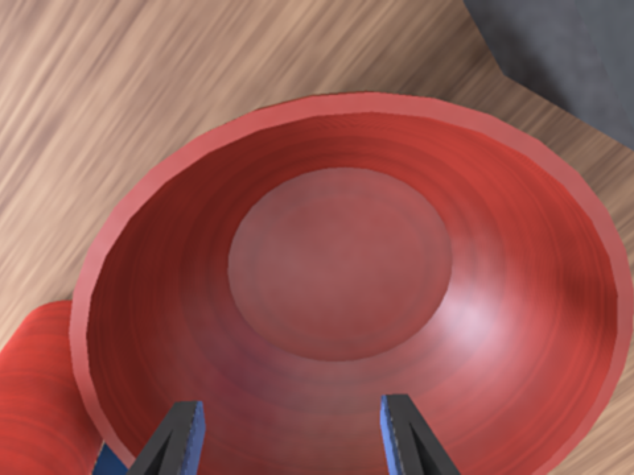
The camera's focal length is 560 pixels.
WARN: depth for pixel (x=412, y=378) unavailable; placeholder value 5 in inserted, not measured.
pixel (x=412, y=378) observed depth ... 6 in
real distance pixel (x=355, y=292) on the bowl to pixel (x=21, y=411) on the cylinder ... 3 in
